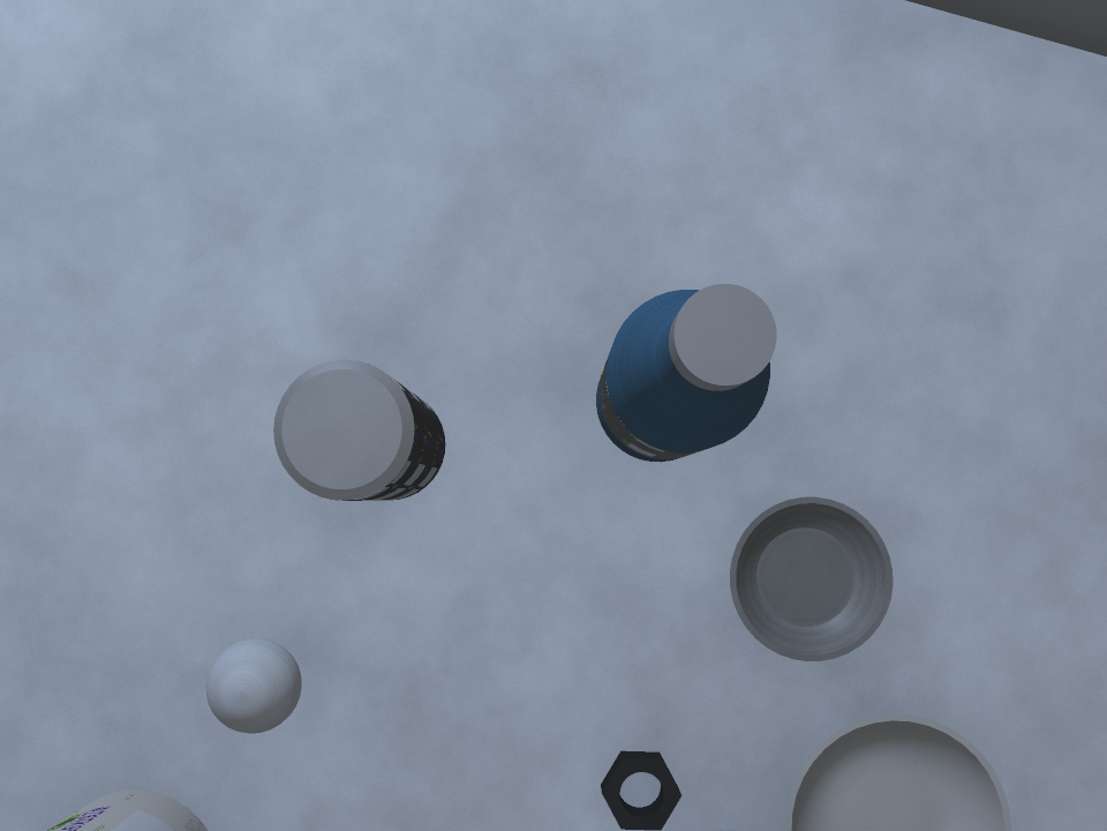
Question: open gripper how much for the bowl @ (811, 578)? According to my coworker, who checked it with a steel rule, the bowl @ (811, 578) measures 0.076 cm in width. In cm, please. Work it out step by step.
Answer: 0.076 cm can't be right, so I'll go by the picture.
Depth: about 55.3 cm
Endpoints: (730, 579), (891, 579)
Apparent size = 891 - 730 = 161 px
Focal length: about 1180 px
True size = depth * apparent size / focal length = 55.3 * 161 / 1180 = 7.5 cm
